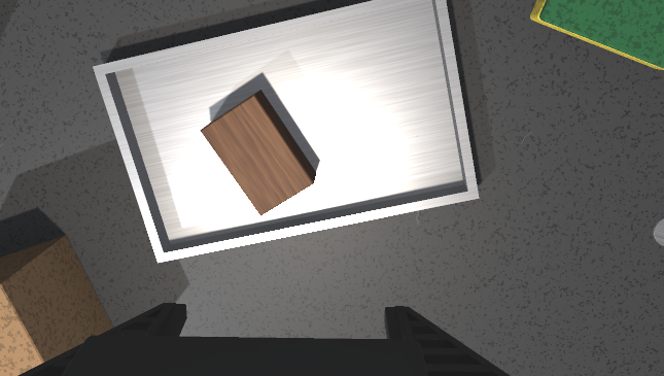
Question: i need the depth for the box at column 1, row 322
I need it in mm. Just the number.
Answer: 342

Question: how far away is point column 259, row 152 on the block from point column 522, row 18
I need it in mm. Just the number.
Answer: 184

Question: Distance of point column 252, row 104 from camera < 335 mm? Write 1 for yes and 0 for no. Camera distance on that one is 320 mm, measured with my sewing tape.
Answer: 1

